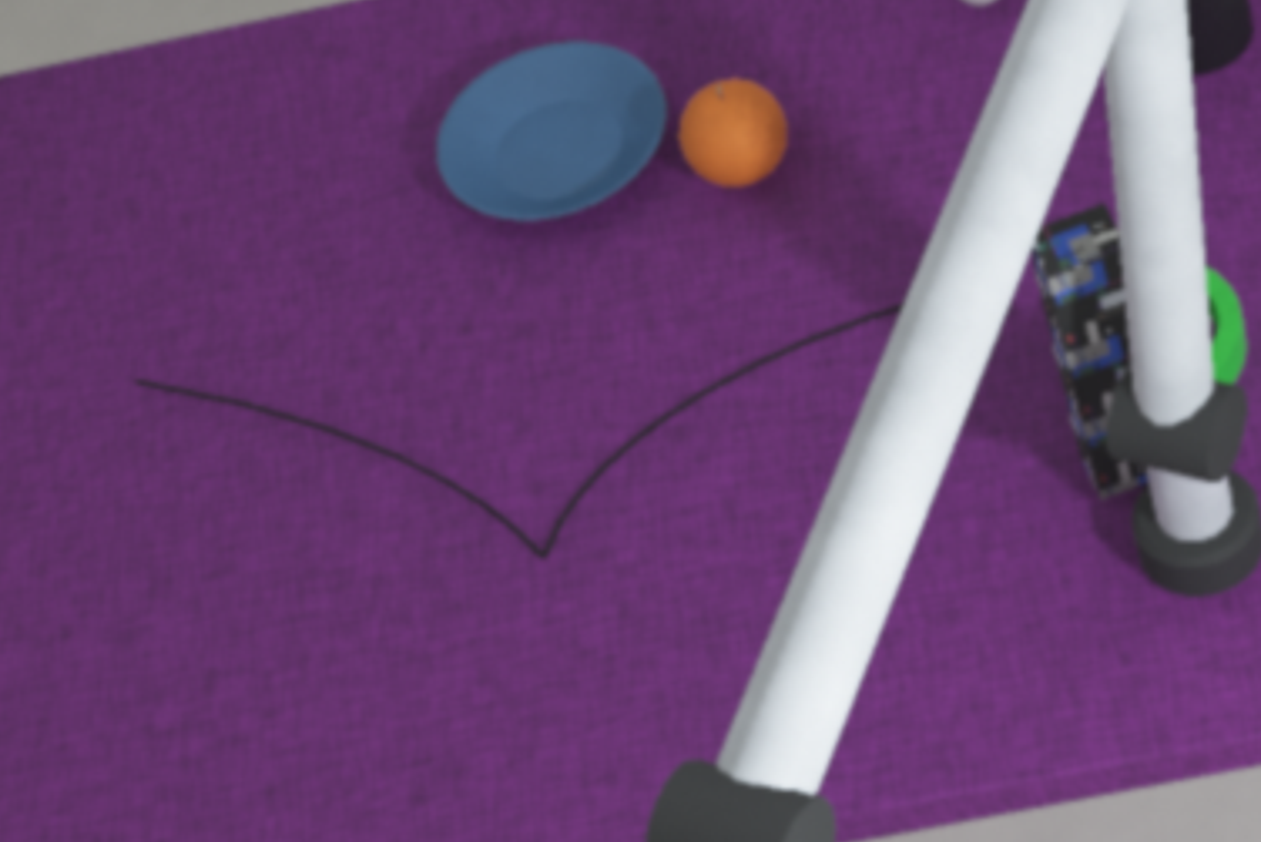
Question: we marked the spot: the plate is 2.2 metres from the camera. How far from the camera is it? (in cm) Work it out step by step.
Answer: Distance from the camera ≈ 220.0 cm (as stated)
So the depth is 220.0 cm.
